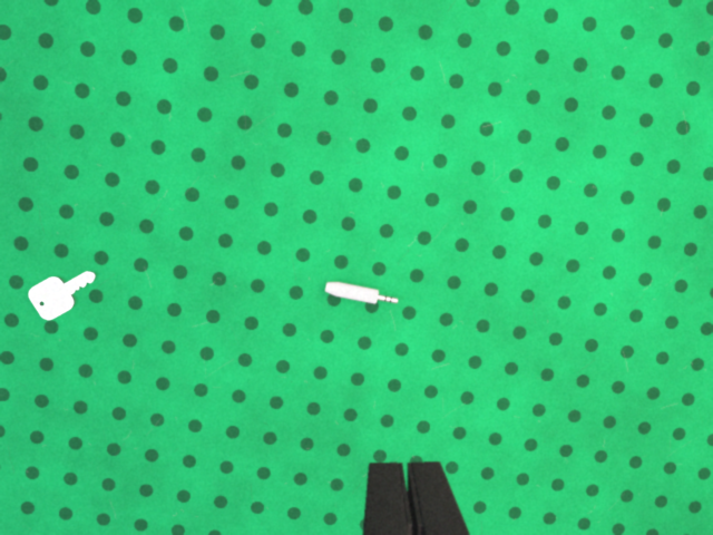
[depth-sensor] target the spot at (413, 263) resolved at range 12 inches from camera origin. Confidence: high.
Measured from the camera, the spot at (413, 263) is 12 inches away.
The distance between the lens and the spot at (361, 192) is 12 inches.
